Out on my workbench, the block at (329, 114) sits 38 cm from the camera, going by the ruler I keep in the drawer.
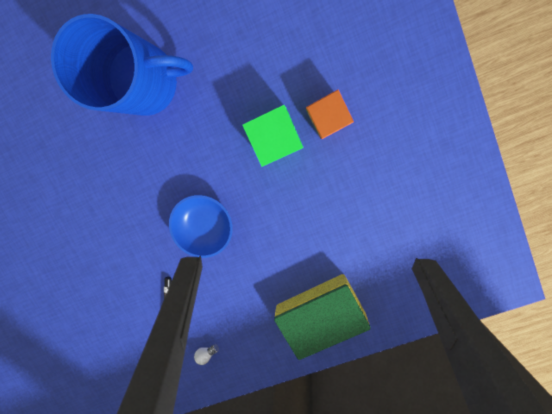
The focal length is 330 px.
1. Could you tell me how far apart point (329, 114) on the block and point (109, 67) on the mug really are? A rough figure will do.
From point (329, 114) on the block to point (109, 67) on the mug it is 28 cm.
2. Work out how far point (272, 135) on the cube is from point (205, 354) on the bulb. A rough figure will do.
The 3D distance between point (272, 135) on the cube and point (205, 354) on the bulb comes to 33 cm.
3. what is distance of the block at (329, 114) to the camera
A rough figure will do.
Seen from the camera, the block at (329, 114) lies at a depth of 38 cm.
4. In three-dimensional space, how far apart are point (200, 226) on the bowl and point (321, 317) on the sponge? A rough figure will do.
The vector from point (200, 226) on the bowl to point (321, 317) on the sponge has a length of 20 cm.
